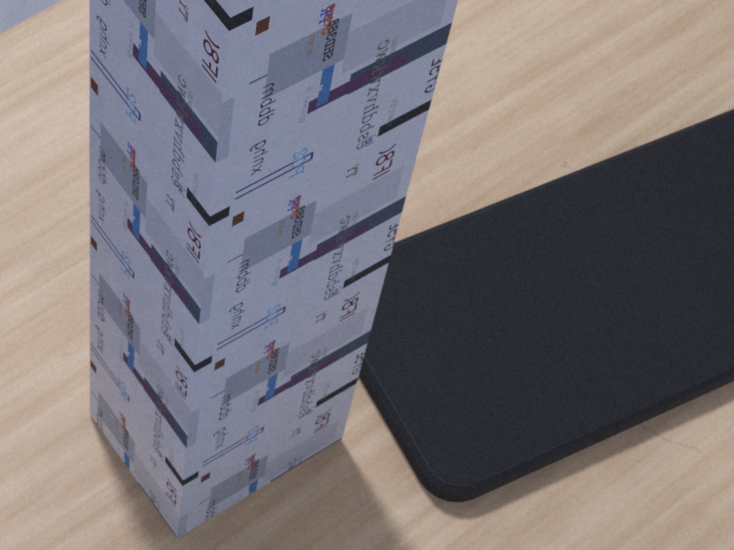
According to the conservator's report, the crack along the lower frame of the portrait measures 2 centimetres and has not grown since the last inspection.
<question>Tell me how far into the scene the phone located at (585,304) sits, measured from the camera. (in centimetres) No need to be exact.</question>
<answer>49 centimetres.</answer>
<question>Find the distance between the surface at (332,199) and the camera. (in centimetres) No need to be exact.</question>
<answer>35 centimetres.</answer>
